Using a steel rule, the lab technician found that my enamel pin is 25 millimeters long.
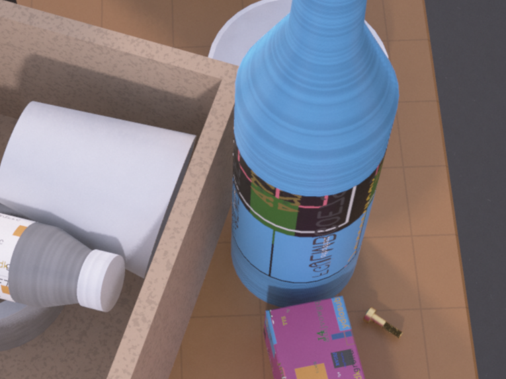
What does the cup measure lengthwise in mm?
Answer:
93
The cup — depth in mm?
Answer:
619
